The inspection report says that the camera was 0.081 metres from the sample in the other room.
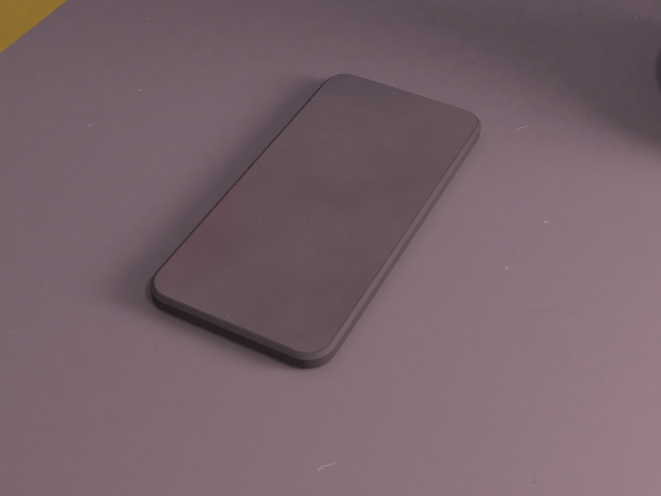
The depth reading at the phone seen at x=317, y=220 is 0.41 metres.
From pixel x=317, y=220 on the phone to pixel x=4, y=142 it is 0.15 metres.
